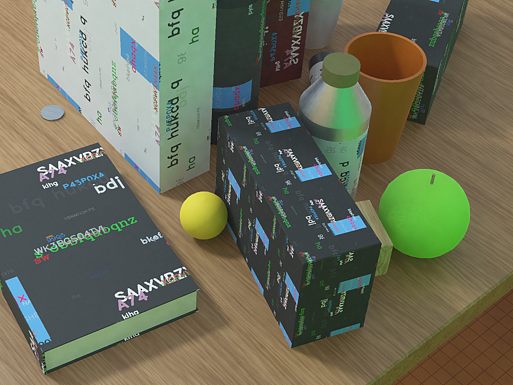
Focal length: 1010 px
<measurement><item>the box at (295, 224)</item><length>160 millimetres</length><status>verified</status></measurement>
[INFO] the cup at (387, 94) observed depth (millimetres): 708
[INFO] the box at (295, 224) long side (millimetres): 160
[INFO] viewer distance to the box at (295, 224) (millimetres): 604
